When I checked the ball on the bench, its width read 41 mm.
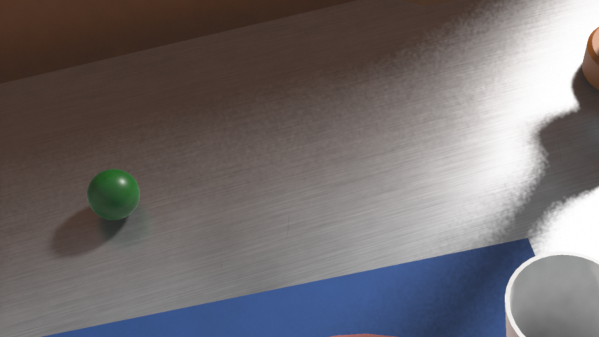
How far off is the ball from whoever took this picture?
The camera is 739 mm from the ball.
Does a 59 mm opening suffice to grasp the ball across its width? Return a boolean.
True
